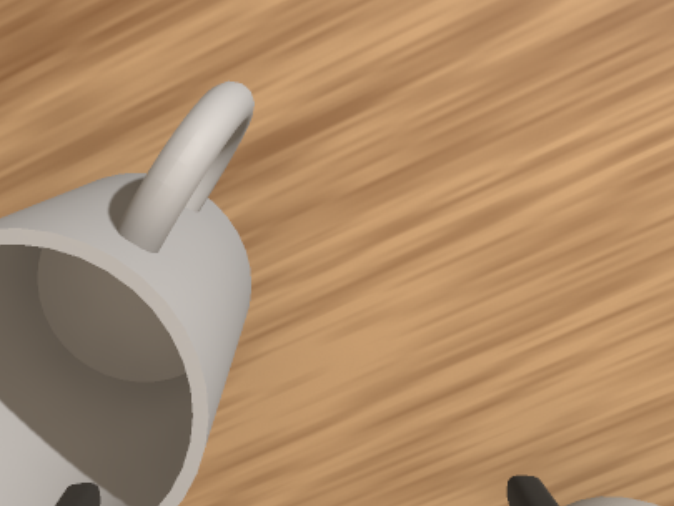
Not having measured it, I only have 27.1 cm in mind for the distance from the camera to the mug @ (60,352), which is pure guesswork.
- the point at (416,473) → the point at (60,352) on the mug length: 12.2 cm
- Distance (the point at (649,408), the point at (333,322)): 10.6 cm
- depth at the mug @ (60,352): 22.4 cm
